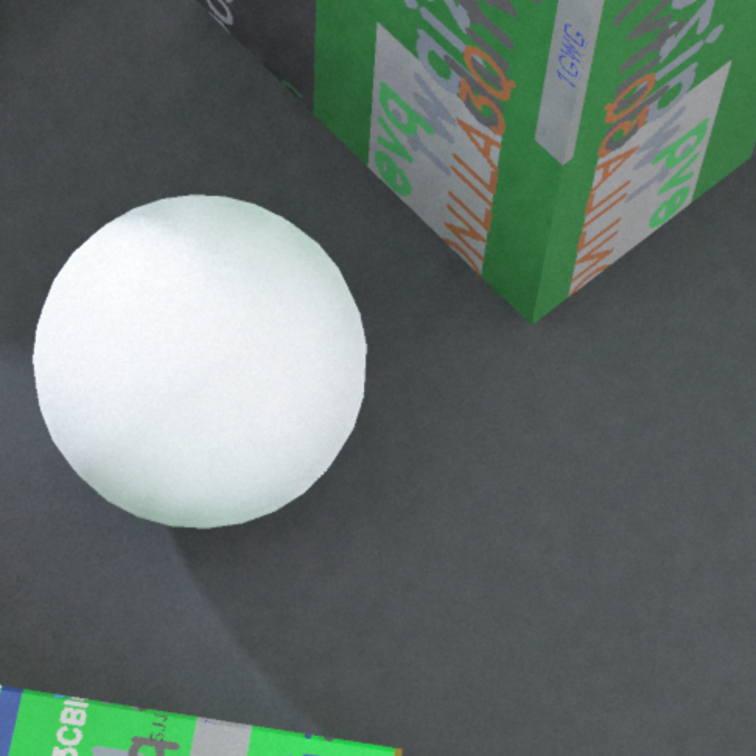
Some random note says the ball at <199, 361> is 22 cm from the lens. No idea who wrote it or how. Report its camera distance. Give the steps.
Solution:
Actual size ≈ 4.2 cm
Edge pixels: (83, 244), (317, 478)
Apparent size = √((317 - 83)² + (478 - 244)²) = 331 px
Focal length ≈ 2380 px
Depth = focal length × actual size / apparent size = 2380 × 4.2 / 331 = 30.2 cm
